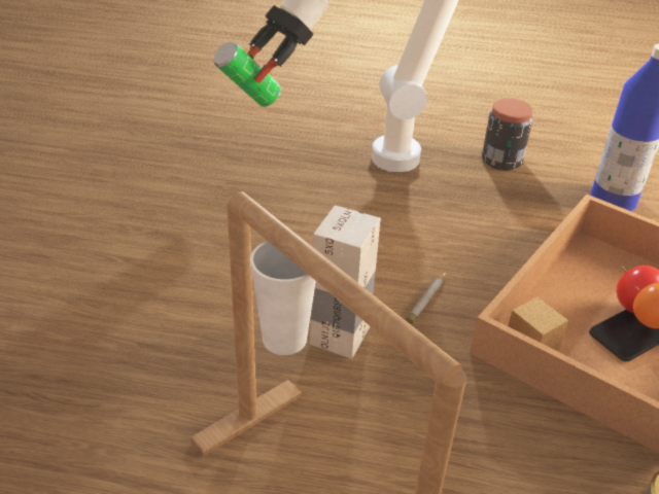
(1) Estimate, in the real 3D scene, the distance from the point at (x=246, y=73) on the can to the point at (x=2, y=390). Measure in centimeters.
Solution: 65.3 centimetres
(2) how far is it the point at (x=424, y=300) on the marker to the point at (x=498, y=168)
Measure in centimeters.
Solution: 44 centimetres
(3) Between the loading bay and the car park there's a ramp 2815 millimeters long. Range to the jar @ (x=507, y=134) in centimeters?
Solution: 148.3 centimetres
